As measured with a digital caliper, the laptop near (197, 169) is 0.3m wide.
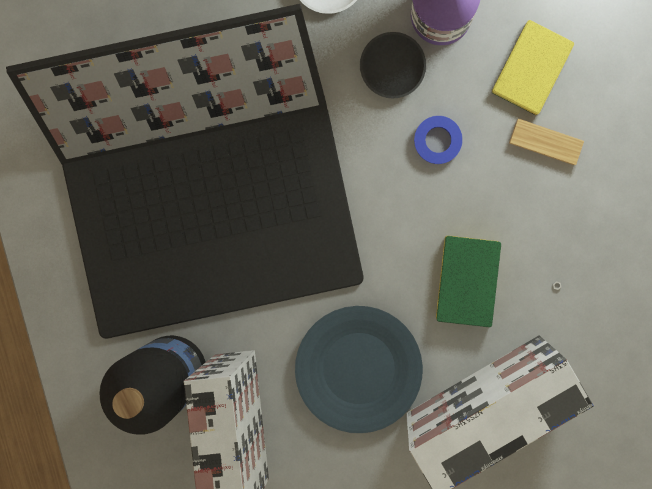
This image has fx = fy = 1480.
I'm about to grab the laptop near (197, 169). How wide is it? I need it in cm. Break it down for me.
Actual size = 30.0 cm (from the question)
Answer: 30.0 cm
